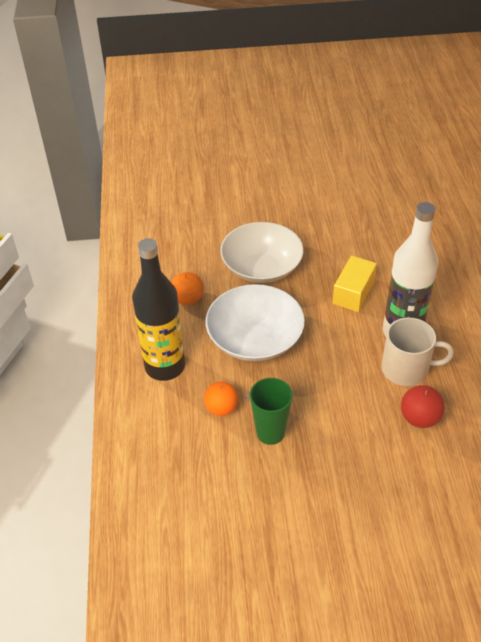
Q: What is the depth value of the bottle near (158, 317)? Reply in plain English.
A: The depth is 4.4 ft.
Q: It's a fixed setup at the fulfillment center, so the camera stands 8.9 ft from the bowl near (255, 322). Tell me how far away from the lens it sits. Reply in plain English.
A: The stated value is 8.9 ft.
